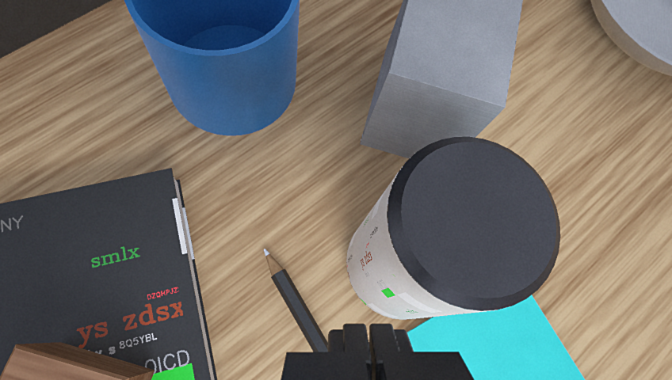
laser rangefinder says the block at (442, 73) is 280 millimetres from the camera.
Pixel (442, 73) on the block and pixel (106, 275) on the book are 256 millimetres apart.
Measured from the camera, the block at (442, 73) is 280 millimetres away.
